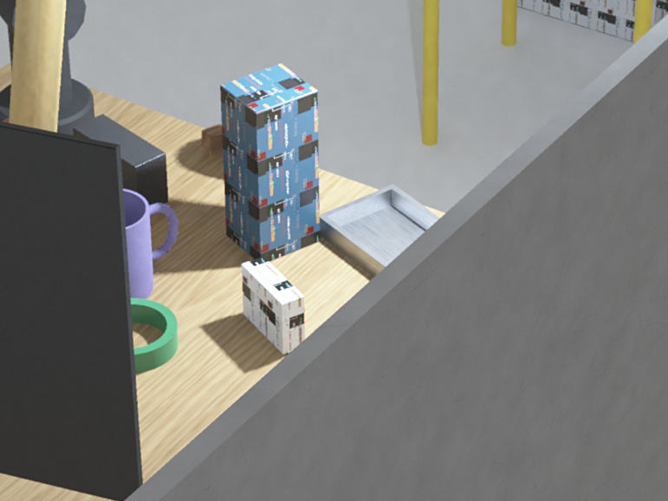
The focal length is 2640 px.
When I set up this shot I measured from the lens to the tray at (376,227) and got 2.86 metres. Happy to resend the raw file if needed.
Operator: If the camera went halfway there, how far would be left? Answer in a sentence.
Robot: That comes to 1.43 metres.
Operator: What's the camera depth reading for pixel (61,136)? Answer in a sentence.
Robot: The depth is 2.17 metres.
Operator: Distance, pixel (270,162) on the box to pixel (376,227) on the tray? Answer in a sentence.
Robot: I get 0.17 metres.
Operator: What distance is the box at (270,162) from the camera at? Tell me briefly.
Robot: Depth: 2.75 metres.
